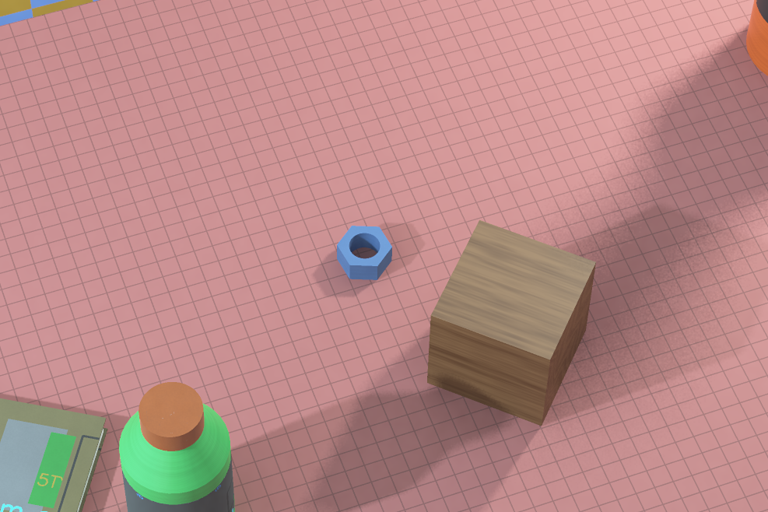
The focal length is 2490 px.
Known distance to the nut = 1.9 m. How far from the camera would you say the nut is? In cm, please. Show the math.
Depth = 190.0 cm (your figure)
There's nothing to calculate: the depth is 190.0 cm.
